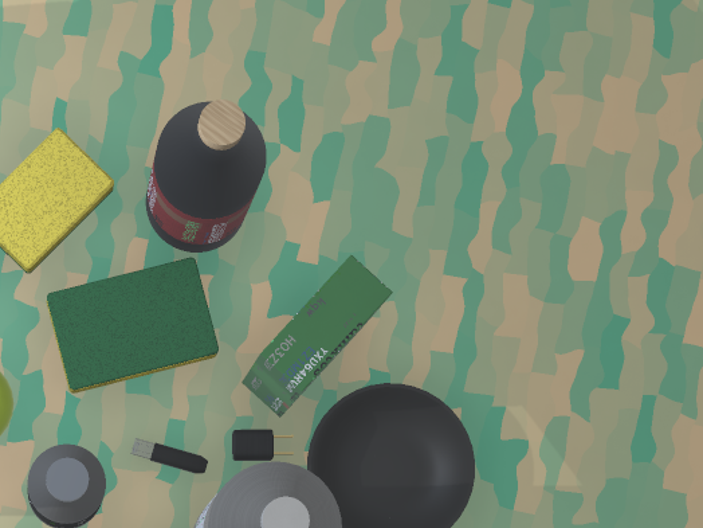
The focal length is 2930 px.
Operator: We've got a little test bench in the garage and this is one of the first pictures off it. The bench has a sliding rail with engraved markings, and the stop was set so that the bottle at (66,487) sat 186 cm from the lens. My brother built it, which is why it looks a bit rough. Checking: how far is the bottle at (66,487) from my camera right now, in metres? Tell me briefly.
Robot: The depth is 1.86 m.
